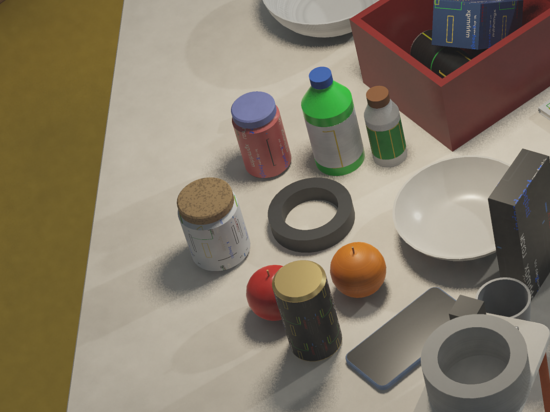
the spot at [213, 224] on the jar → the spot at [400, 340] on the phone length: 0.28 m
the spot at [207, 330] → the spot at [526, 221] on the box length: 0.44 m
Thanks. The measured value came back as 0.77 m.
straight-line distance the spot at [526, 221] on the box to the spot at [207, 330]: 0.77 m
